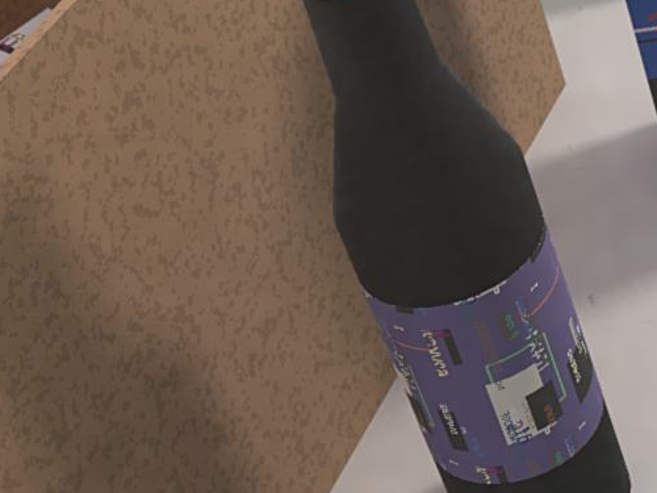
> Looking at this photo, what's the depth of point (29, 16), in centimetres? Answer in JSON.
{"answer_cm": 90.4}
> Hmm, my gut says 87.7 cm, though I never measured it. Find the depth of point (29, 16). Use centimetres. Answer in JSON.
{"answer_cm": 90.4}
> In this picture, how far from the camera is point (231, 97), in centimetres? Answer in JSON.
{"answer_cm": 56.2}
